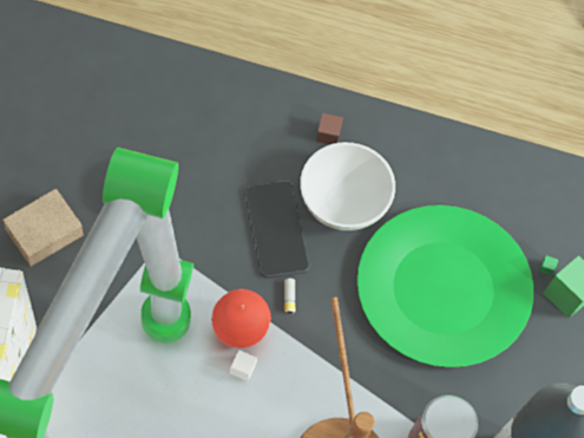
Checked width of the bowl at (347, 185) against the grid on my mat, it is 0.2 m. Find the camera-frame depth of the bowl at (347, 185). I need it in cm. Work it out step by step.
Physical size ≈ 20.0 cm, as given
Opposite edges: (315, 154), (379, 218)
Apparent size = √((379 - 315)² + (218 - 154)²) = 91 px
Focal length ≈ 1250 px
Distance from the camera = focal length · physical size / apparent size = 1250 · 20.0 / 91 = 274.7 cm
